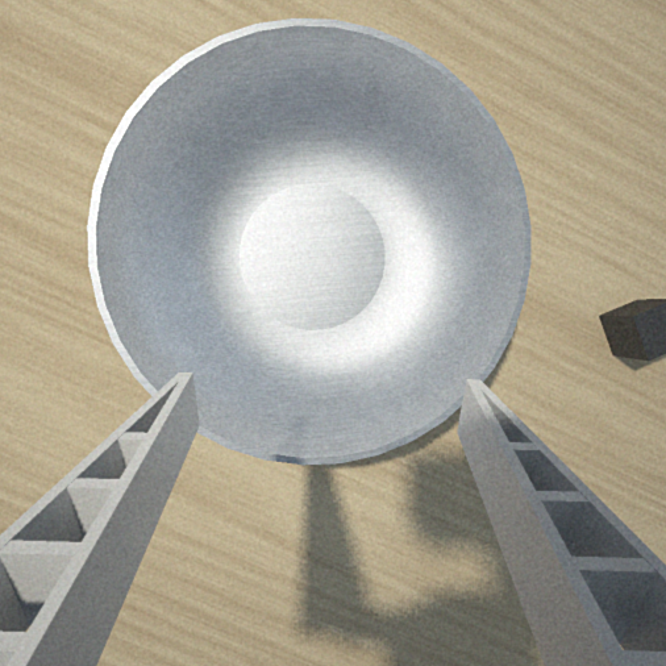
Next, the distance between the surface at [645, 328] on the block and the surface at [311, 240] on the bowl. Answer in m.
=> about 0.174 meters
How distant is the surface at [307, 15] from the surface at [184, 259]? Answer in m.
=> about 0.141 meters
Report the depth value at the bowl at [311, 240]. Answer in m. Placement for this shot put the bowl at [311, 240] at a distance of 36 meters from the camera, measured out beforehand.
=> About 0.226 meters, going by the photo. Is 36 meters a typo?
